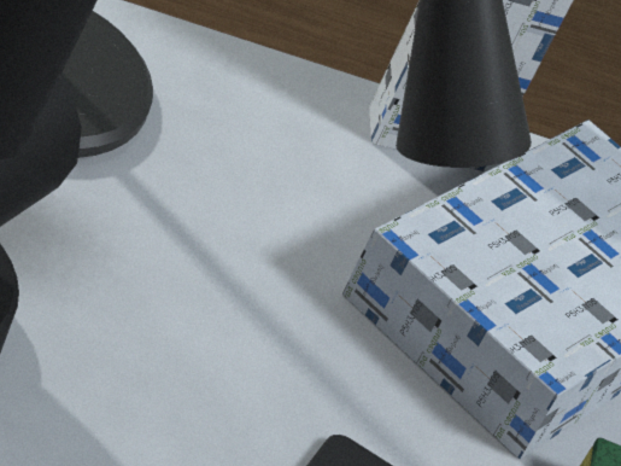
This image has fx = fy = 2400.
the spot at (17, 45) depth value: 1155 mm
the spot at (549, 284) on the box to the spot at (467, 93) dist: 236 mm
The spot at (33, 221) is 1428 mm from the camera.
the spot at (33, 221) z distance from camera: 1428 mm
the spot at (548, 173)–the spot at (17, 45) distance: 485 mm
